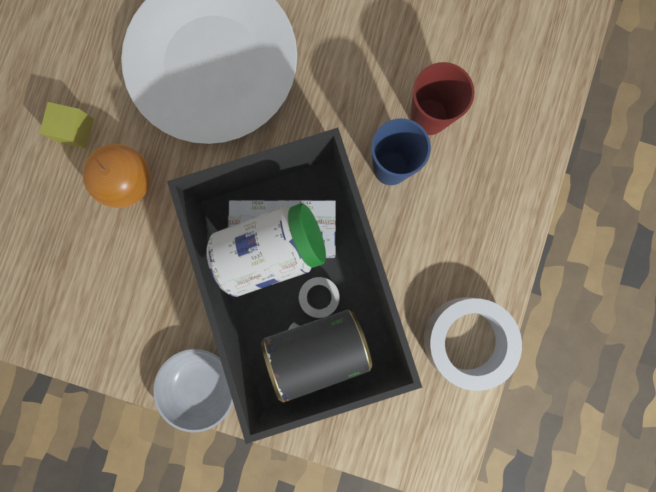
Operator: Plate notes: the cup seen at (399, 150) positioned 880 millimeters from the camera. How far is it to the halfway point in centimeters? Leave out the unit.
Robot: 44
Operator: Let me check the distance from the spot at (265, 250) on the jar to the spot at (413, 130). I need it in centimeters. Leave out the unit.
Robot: 28.4
